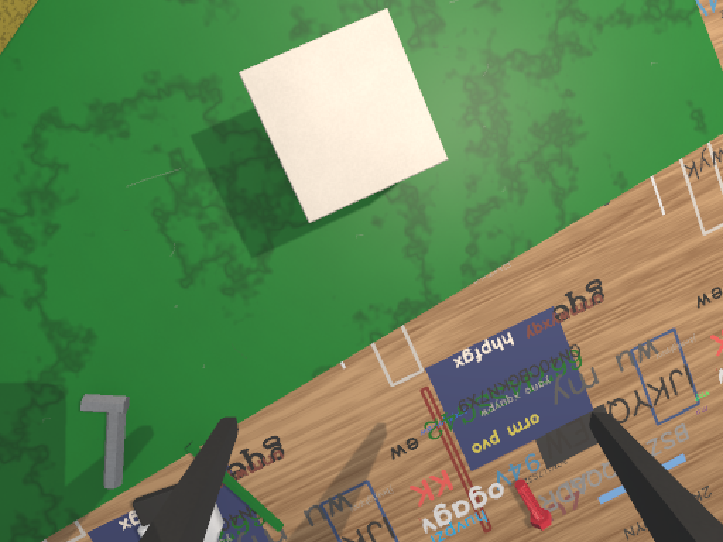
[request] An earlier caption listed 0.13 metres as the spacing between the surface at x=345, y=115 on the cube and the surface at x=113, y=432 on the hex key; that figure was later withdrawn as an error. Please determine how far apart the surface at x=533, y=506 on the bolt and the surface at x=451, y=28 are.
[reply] 0.224 metres
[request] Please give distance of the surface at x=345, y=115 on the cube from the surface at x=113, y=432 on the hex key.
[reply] 0.161 metres
